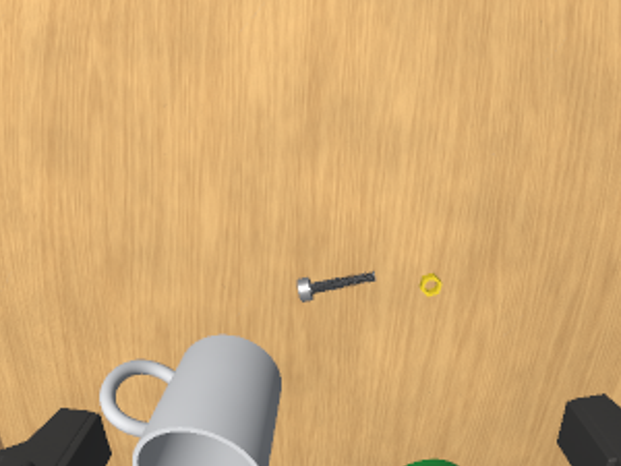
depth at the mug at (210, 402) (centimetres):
26
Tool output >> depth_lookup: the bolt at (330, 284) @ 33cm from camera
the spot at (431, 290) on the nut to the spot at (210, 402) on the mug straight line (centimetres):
17
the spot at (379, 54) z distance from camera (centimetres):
30
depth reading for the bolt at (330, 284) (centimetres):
33
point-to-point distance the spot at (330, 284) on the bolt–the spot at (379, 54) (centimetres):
15
